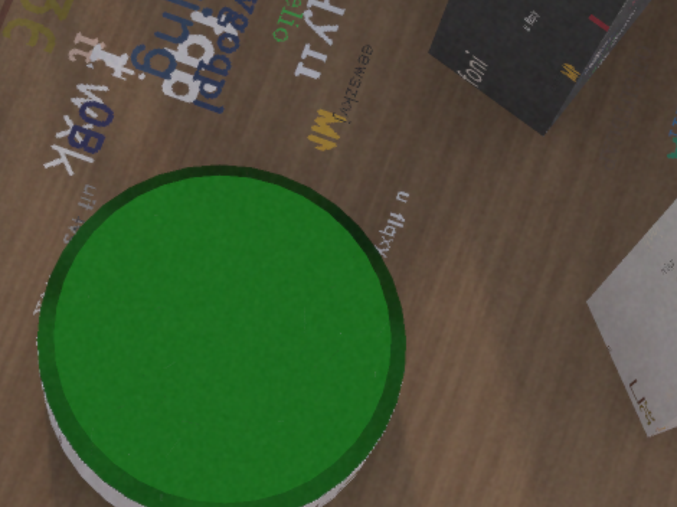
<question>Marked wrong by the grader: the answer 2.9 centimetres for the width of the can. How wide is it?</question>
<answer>about 8.4 centimetres</answer>
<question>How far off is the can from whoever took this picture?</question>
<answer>about 44.9 centimetres</answer>
